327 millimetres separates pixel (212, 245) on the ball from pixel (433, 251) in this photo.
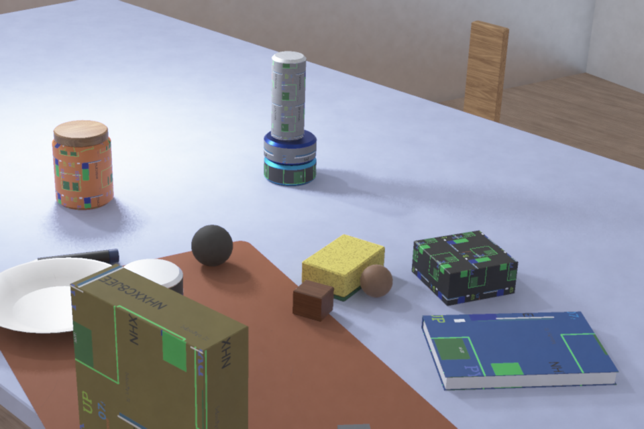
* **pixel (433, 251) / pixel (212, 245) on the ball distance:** 327 millimetres
